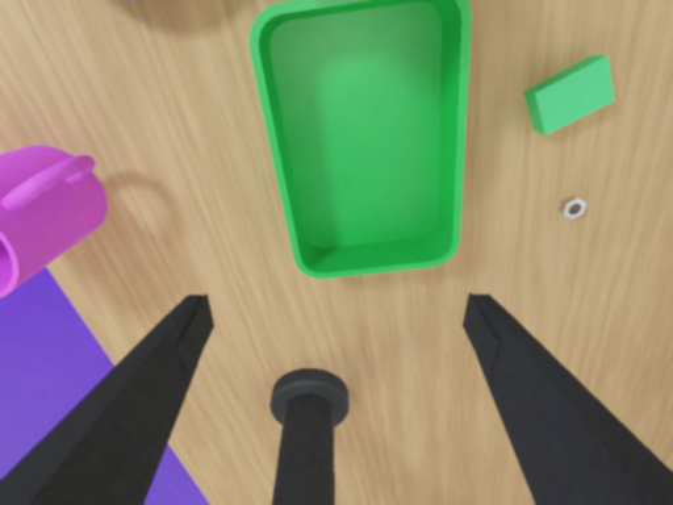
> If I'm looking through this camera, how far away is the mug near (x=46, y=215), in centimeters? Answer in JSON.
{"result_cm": 23.1}
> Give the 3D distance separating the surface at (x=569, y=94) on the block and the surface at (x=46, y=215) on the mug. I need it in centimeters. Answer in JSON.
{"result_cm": 36.1}
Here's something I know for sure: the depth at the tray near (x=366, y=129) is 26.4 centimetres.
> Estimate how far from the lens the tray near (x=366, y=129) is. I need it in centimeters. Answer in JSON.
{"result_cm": 26.4}
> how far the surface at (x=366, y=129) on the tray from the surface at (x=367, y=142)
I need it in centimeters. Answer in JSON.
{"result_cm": 1}
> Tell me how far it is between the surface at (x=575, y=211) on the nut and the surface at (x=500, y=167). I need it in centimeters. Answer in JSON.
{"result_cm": 7.9}
